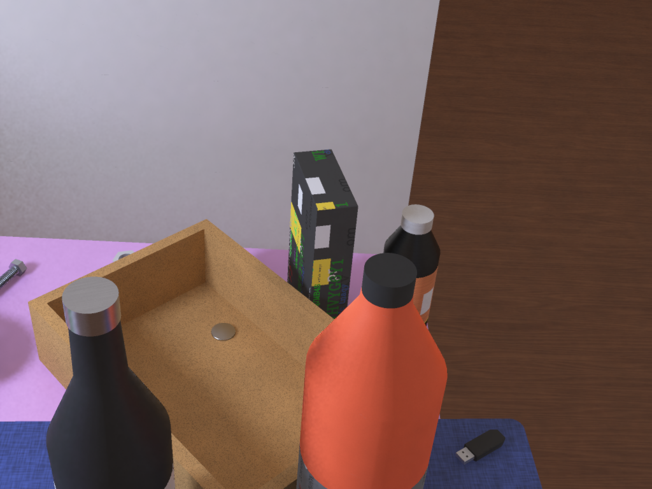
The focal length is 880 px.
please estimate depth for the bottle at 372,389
around 20.1 in
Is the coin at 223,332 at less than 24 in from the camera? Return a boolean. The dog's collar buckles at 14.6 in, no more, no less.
false
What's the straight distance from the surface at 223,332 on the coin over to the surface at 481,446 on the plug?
around 10.8 in
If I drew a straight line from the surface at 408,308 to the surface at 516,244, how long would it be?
around 71.2 in
